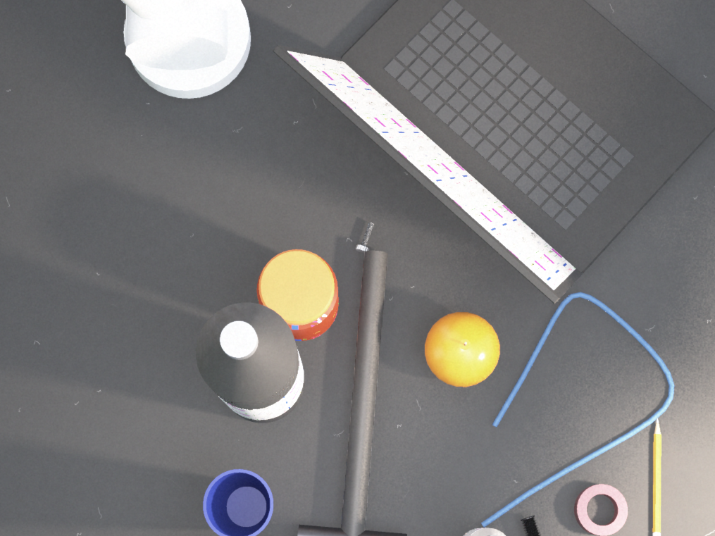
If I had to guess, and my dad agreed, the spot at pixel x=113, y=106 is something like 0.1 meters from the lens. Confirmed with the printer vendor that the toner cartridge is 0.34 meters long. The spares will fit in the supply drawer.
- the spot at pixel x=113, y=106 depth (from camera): 1.46 meters
